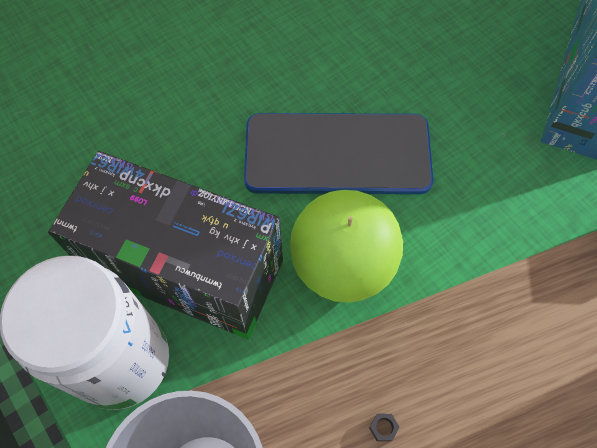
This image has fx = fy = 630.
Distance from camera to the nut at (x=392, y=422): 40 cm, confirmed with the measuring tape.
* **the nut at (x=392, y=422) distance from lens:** 40 cm
